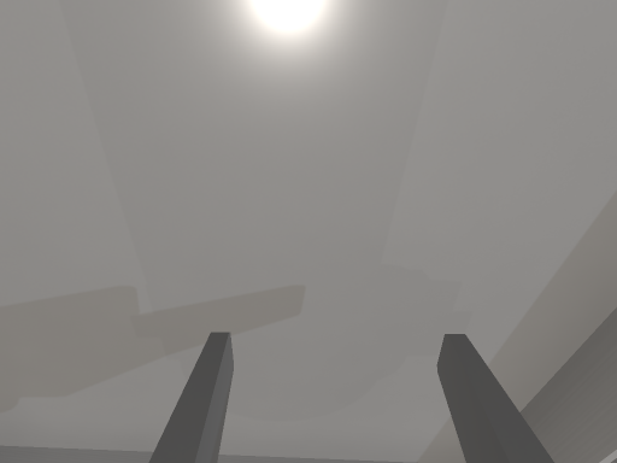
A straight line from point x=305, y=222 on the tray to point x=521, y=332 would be 112 mm long.
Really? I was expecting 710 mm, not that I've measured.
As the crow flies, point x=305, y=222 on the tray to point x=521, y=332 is 112 mm.
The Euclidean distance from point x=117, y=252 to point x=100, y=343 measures 52 mm.
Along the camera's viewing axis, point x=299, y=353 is 176 mm out.
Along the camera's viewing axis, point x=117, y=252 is 138 mm out.
